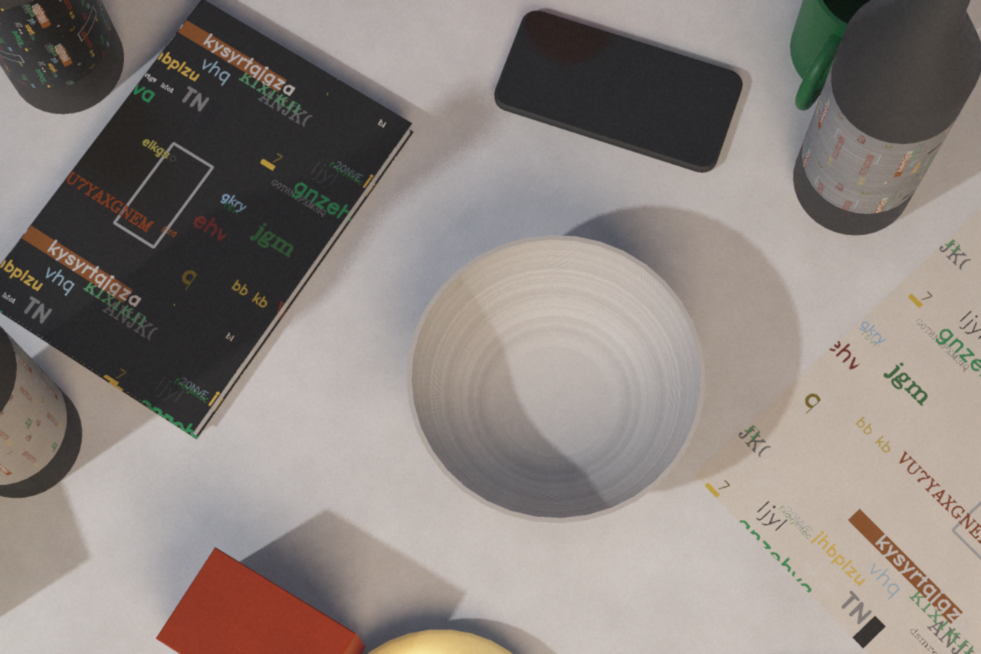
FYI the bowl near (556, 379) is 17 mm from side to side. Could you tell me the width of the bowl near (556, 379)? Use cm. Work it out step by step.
17 mm can't be right, so I'll go by the picture.
Distance ≈ 105.6 cm
Endpoints: (424, 445), (687, 313)
Apparent size = √((687 - 424)² + (445 - 313)²) = 294 px
Focal length ≈ 1800 px
Physical size = distance × apparent size / focal length = 105.6 × 294 / 1800 = 17.2 cm
